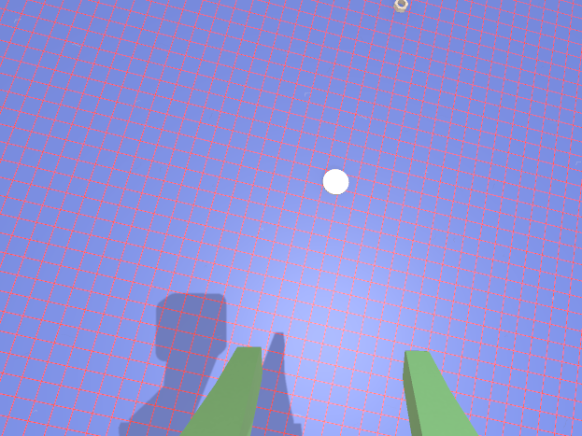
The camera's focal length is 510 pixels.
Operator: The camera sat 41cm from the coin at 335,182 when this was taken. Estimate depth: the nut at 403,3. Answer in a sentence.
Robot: The range from the camera to the nut at 403,3 is 44.8cm.
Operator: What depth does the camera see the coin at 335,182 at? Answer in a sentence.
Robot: The distance from the camera to the coin at 335,182 is 41cm.
